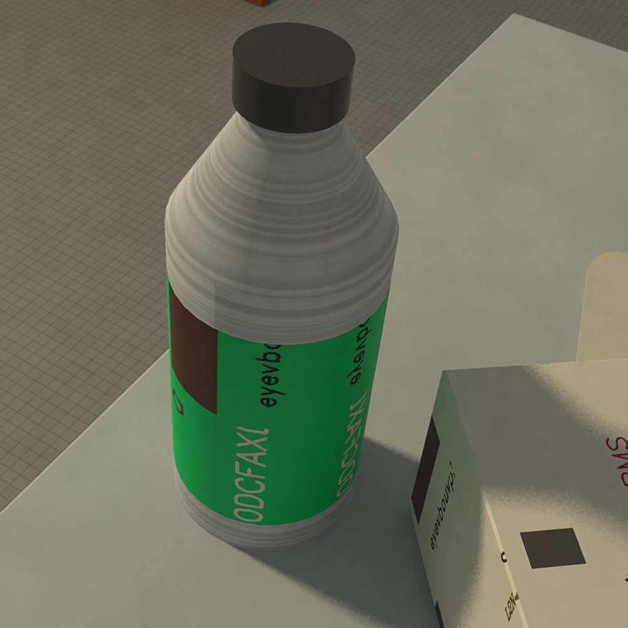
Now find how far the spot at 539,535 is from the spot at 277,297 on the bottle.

0.094 meters

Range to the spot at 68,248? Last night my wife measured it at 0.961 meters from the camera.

0.961 meters

